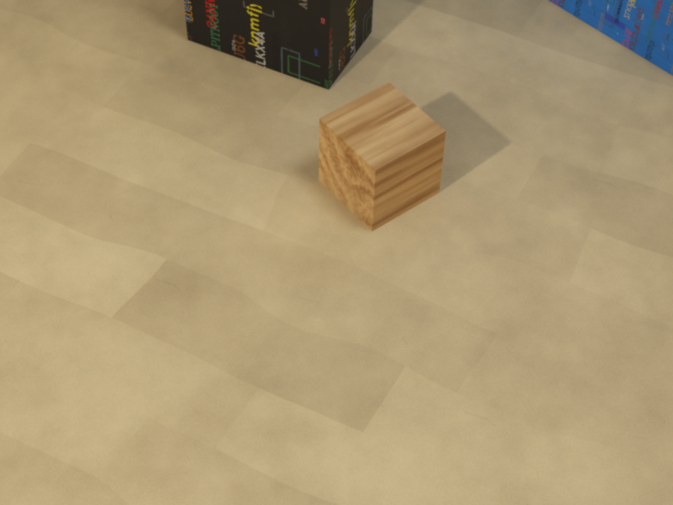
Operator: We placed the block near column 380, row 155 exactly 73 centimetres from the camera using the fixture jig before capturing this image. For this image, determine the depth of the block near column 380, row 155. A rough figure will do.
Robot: 73 centimetres
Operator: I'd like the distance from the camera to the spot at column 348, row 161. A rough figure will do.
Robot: 74 centimetres
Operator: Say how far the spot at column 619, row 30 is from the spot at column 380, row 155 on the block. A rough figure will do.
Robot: 22 centimetres
